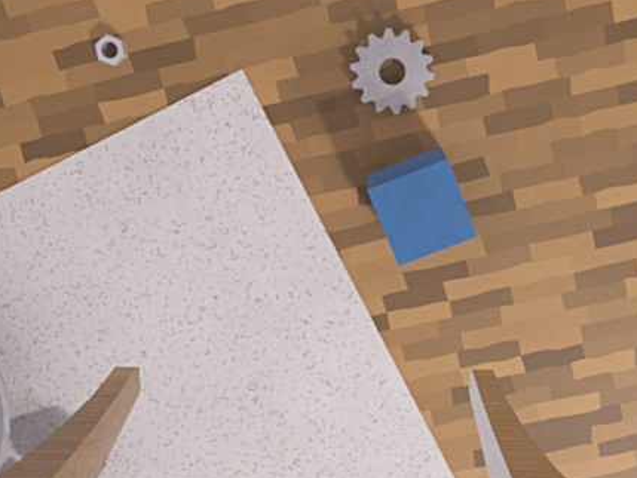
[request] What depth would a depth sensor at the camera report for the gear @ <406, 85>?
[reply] 14.7 inches
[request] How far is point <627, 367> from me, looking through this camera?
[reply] 16.2 inches
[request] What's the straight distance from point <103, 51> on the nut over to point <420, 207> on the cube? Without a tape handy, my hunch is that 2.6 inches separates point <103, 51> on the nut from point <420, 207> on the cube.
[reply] 6.9 inches
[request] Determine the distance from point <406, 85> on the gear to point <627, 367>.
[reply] 7.8 inches
